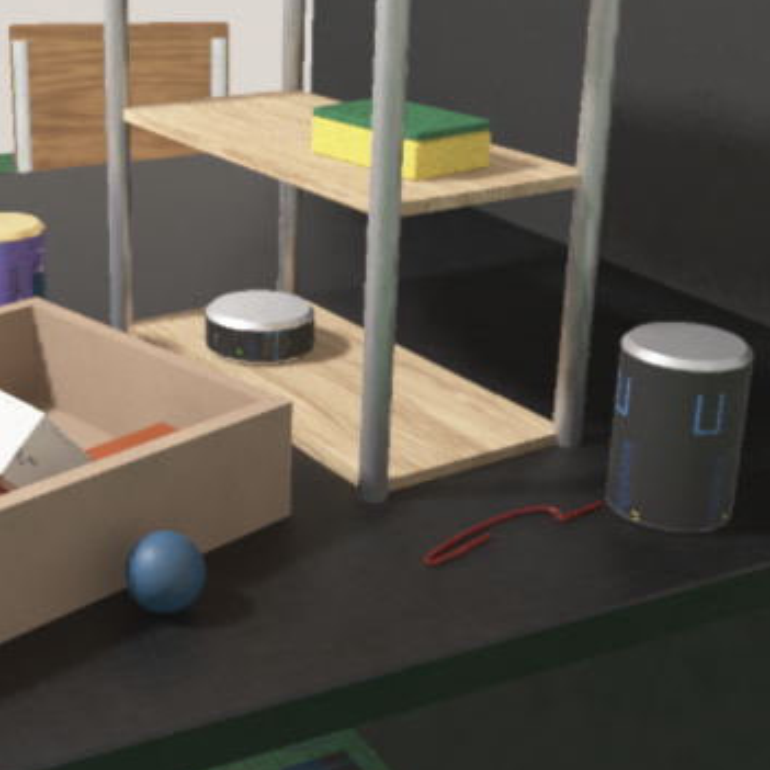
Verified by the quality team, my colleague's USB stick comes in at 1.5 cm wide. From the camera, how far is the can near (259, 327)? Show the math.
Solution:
Physical size ≈ 8.0 cm
Edge pixels: (207, 329), (312, 329)
Size in the image = 312 - 207 = 105 px
Focal length ≈ 1400 px
Distance from the camera = focal length * physical size / size in the image = 1400 * 8.0 / 105 = 106.7 cm
